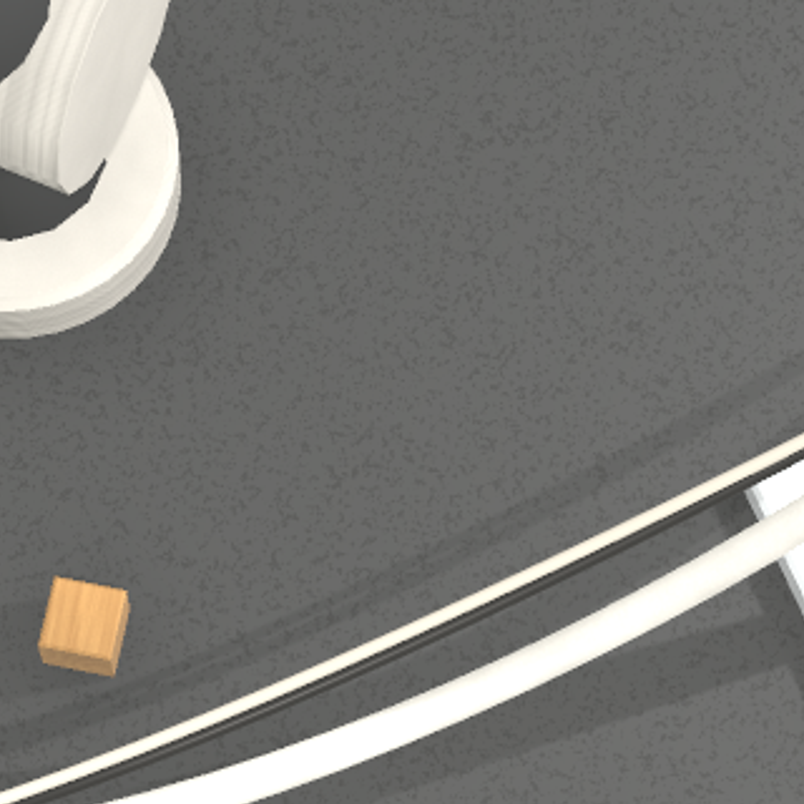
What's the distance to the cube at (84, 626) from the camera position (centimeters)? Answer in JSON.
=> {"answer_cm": 105.5}
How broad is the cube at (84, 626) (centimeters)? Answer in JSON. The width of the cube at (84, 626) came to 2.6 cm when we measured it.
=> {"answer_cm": 2.6}
